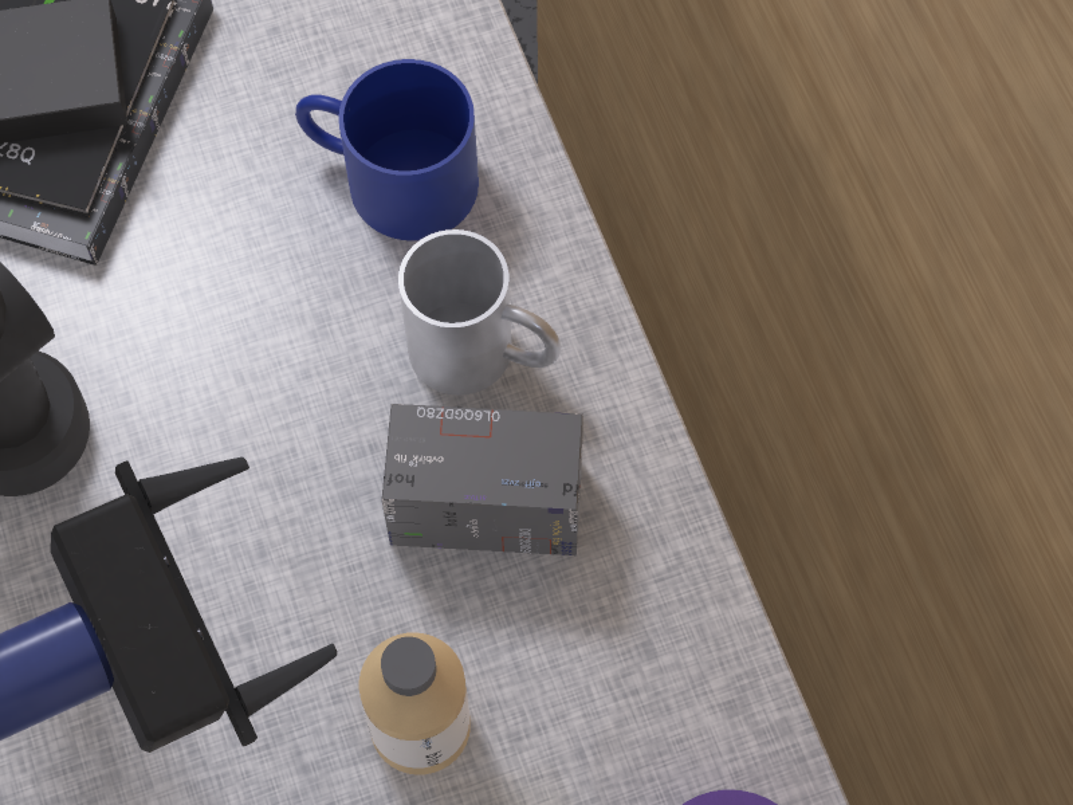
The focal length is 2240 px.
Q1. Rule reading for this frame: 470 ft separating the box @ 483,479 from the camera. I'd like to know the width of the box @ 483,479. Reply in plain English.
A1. 0.4 ft

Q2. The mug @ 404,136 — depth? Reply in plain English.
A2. That's 4.9 ft.

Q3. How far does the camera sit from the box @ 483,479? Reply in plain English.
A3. I think there's been a mix-up: it looks like 4.3 ft, not 470 ft.

